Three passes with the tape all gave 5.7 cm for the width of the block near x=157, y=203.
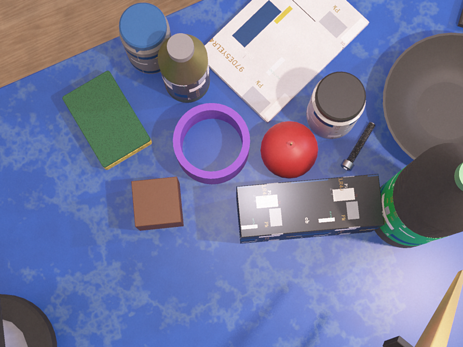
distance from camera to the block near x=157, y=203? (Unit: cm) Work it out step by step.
True size = 5.7 cm (given)
Opposite edges: (133, 206), (181, 201)
Apparent size = √((181 − 133)² + (206 − 201)²) = 48 px
Focal length ≈ 830 px
Depth = focal length × true size / apparent size = 830 × 5.7 / 48 = 98.6 cm
